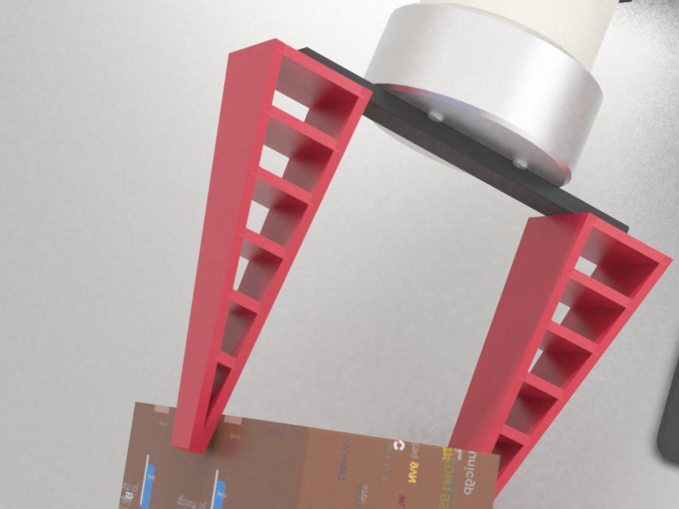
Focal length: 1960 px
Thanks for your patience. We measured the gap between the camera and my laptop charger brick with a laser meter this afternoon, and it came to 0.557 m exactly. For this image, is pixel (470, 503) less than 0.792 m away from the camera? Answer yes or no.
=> Yes.
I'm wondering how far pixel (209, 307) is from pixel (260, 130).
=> 0.057 m
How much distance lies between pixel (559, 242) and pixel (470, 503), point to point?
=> Approximately 0.123 m.
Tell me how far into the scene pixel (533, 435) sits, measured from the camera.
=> Roughly 0.635 m from the viewpoint.
